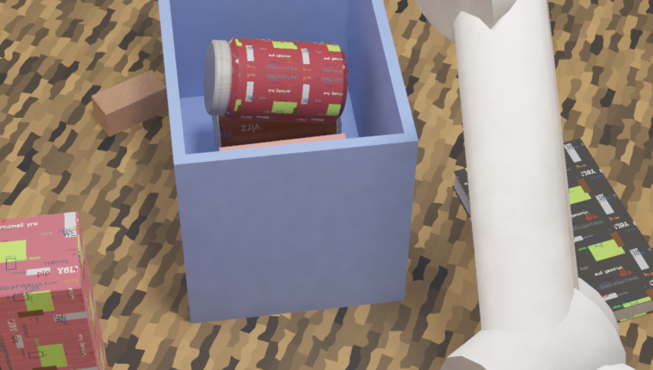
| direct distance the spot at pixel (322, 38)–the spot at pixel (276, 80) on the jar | 8 inches |
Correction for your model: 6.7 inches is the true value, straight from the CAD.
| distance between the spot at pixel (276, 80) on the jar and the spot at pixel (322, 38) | 6.7 inches |
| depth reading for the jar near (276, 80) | 40.9 inches |
